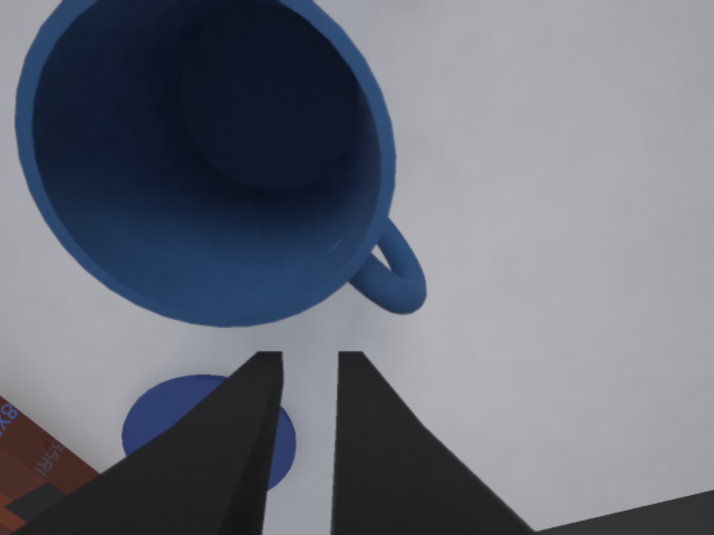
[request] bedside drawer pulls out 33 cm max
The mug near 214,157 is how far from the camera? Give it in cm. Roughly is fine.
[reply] 19 cm
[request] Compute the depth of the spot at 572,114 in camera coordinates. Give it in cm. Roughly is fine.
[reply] 19 cm
